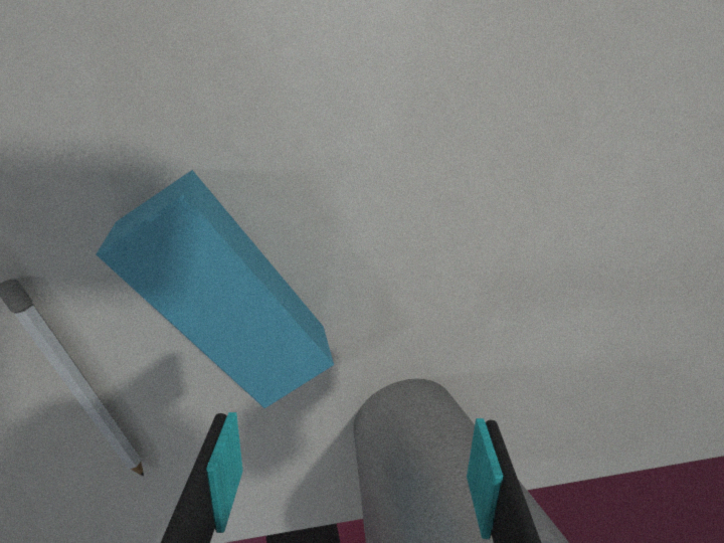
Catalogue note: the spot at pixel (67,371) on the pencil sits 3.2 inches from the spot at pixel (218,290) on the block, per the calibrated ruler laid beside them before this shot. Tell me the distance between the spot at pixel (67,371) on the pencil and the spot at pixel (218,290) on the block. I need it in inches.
3.2 inches.

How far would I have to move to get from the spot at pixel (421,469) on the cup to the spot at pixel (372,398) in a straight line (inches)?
2.2 inches.

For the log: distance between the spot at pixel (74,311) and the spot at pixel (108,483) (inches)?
3.9 inches.

